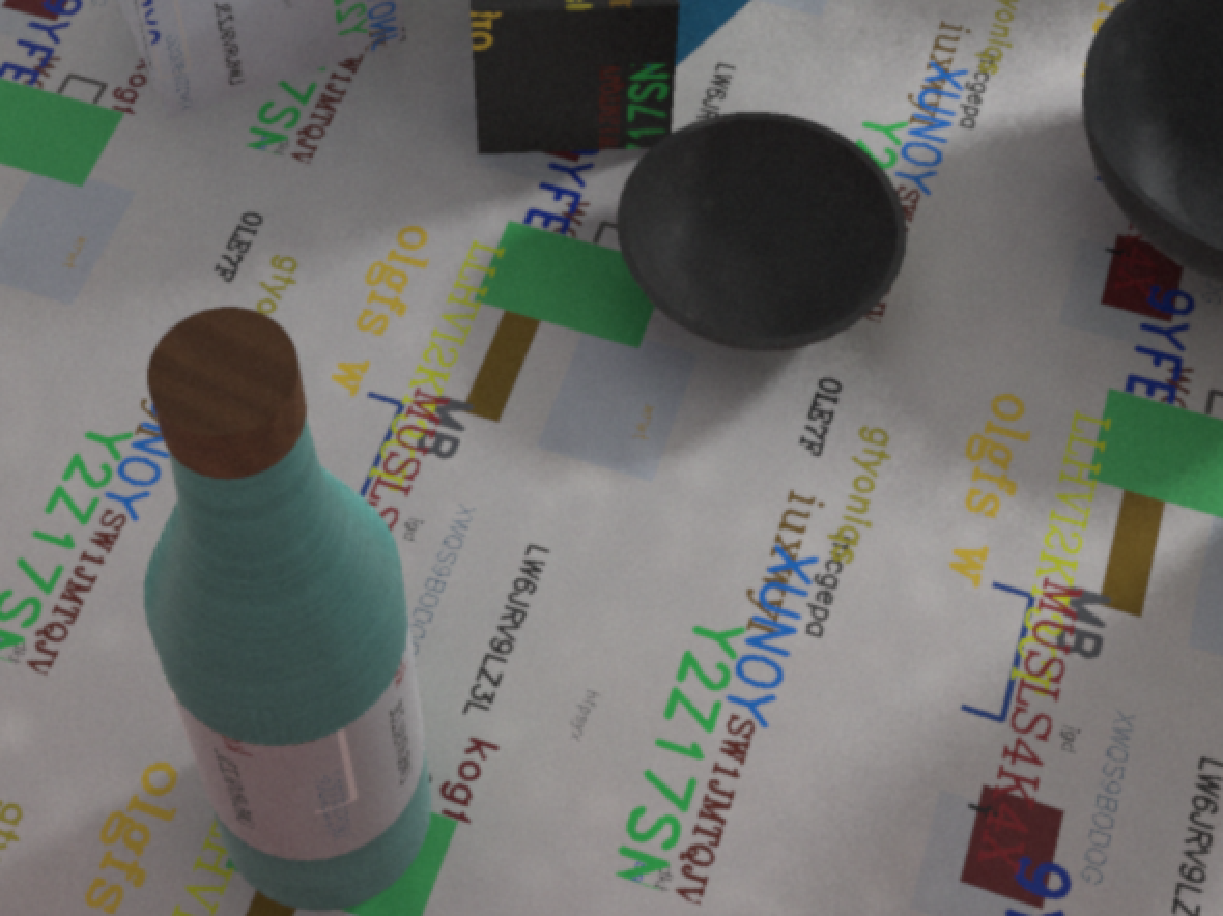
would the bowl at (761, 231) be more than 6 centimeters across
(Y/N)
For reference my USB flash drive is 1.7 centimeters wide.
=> Y
